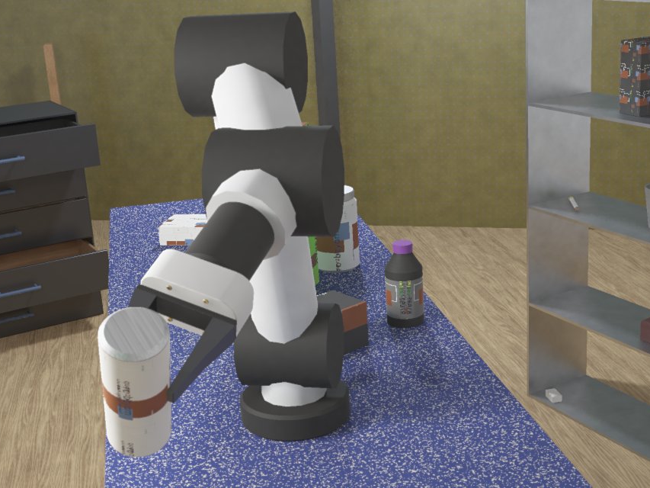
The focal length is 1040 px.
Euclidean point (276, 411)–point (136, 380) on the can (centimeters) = 51
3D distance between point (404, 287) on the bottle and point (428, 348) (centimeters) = 11
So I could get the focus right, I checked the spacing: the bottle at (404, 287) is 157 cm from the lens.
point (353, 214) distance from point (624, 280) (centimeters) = 193
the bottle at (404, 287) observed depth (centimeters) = 157
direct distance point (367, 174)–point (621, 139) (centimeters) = 101
